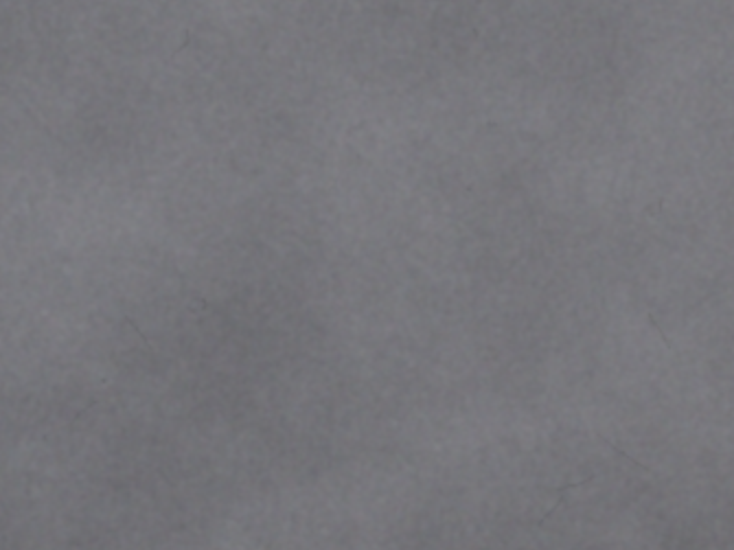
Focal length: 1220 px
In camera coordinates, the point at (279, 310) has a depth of 24.4 cm.
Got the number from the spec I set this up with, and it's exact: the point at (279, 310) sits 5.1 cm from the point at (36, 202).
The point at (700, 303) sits 24.4 cm from the camera.
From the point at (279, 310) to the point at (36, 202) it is 5.1 cm.
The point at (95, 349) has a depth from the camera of 24.2 cm.
